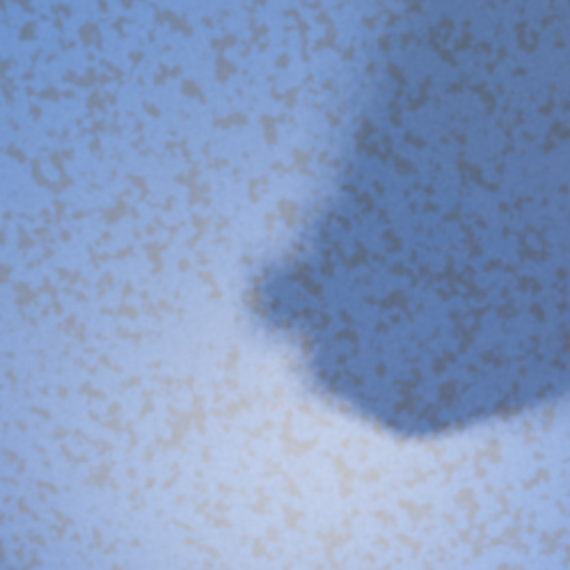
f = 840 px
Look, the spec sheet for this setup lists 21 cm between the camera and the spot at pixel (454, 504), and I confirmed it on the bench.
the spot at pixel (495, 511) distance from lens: 21 cm
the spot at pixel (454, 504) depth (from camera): 21 cm
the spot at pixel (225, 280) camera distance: 22 cm
